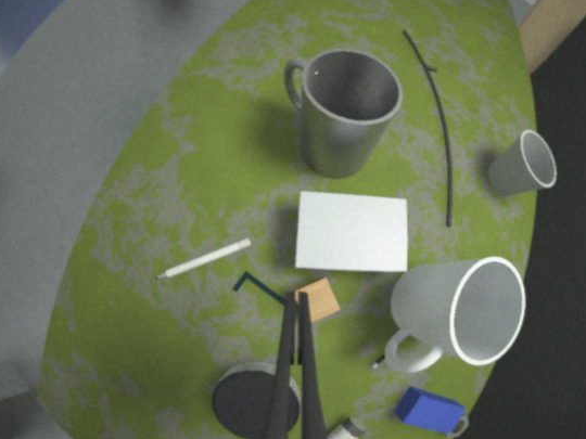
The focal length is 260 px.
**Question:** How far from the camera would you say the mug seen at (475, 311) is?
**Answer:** 19.7 centimetres.

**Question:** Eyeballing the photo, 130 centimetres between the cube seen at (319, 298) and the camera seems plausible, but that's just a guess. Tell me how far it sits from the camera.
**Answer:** 22.1 centimetres.

